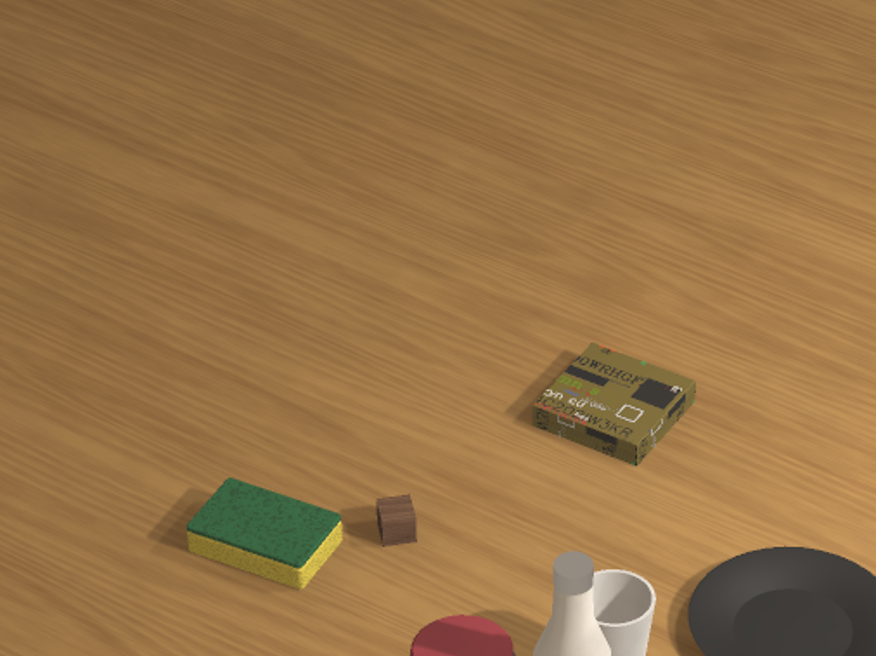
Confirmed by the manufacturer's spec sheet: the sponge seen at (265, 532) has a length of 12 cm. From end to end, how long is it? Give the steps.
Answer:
Actual size ≈ 12.0 cm (given)
Answer: 12.0 cm
